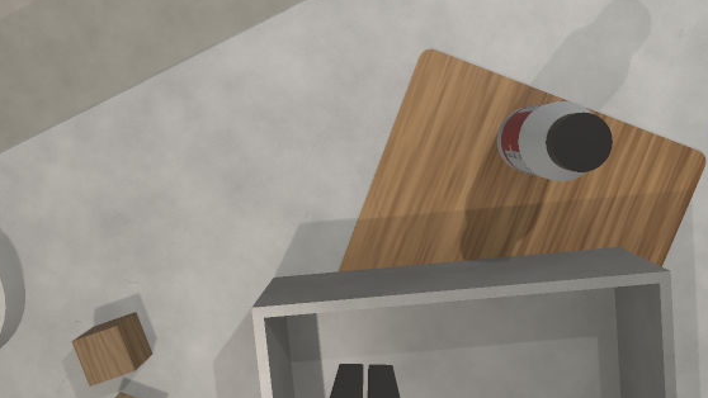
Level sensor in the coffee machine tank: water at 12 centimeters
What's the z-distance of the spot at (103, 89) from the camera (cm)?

118

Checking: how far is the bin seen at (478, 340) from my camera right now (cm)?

43.9

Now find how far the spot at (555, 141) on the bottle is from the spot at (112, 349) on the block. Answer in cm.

30.7

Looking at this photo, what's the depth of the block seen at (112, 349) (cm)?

42.1

